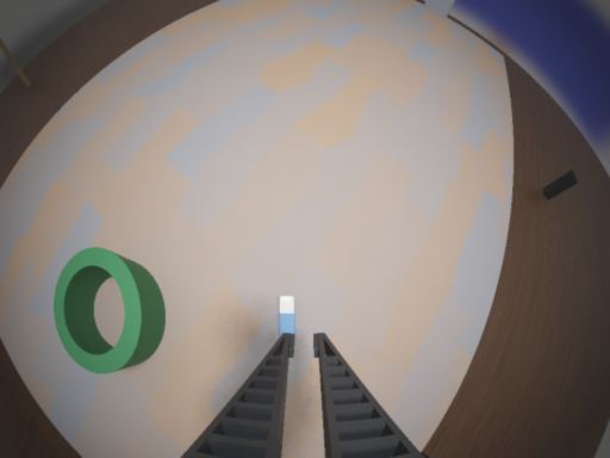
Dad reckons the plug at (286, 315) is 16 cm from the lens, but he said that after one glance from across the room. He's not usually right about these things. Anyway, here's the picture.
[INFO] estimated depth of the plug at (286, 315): 20 cm.
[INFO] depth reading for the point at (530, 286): 98 cm.
